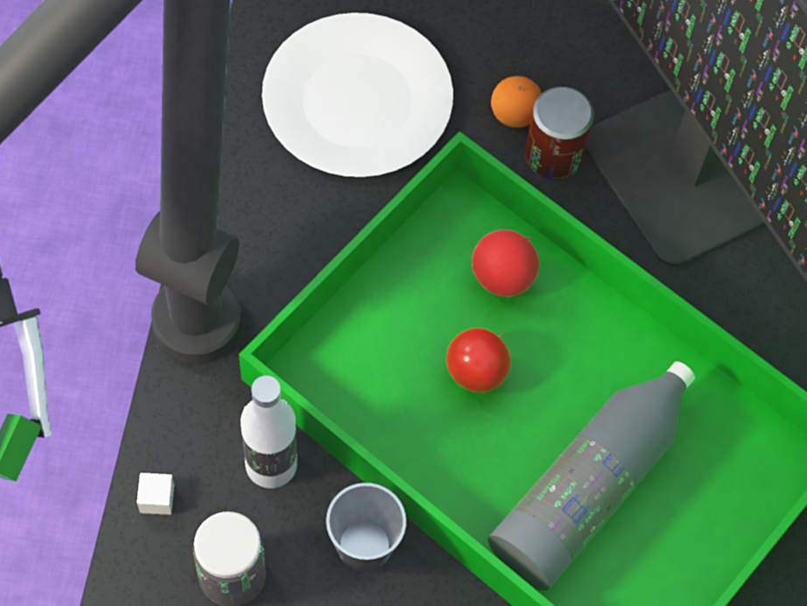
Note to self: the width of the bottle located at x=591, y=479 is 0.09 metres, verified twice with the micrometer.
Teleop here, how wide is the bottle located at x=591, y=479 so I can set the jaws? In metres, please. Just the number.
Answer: 0.09
